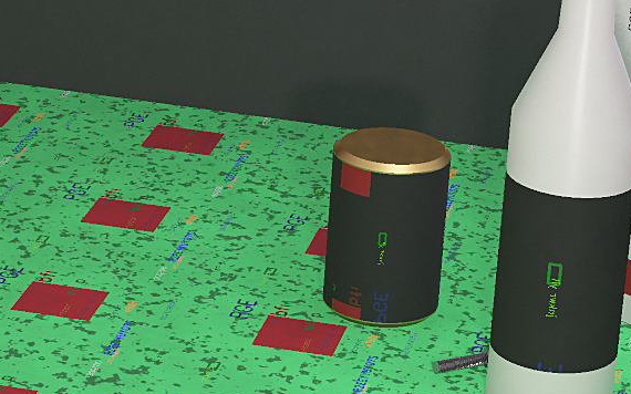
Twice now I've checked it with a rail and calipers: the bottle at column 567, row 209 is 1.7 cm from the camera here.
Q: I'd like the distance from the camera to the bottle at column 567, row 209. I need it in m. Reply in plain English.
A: It looks closer to 1.67 m, so I'd double-check that 1.7 cm.
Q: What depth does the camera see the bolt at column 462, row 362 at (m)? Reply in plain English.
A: 1.79 m, roughly.
